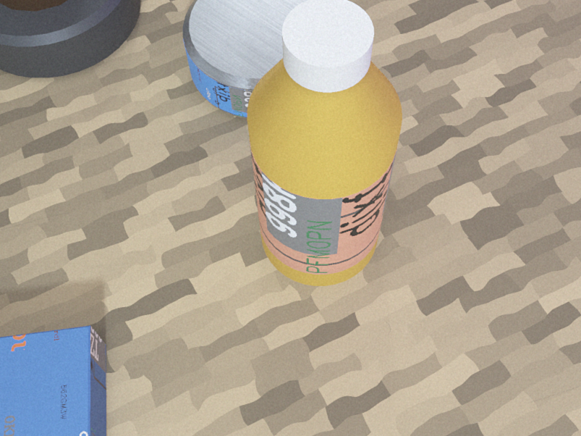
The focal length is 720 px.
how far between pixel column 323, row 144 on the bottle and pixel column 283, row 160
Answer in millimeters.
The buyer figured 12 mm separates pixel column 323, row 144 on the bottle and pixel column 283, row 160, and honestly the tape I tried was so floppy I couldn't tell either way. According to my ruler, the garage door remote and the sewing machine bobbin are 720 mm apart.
17 mm.

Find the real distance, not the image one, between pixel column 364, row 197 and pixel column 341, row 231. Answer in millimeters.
25 mm.

